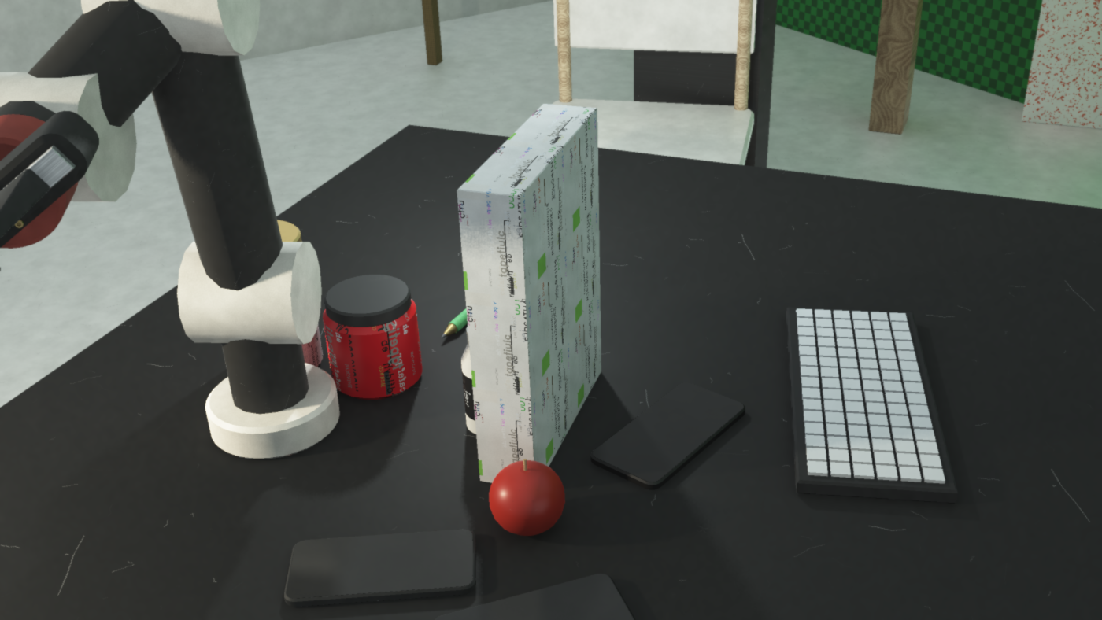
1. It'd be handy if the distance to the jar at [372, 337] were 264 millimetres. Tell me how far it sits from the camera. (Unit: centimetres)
About 107.8 cm.
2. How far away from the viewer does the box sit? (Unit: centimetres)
About 90.8 cm.
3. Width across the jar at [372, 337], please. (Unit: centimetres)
About 8.7 cm.
